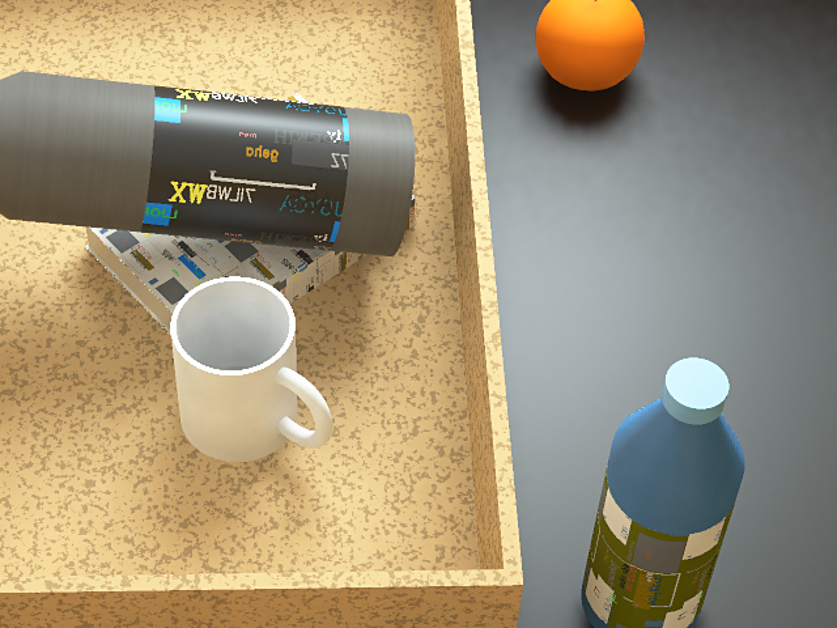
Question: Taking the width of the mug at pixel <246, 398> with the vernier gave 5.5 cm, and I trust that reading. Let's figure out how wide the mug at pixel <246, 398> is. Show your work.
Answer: Real span = 5.5 cm (given)
So the width is 5.5 cm.
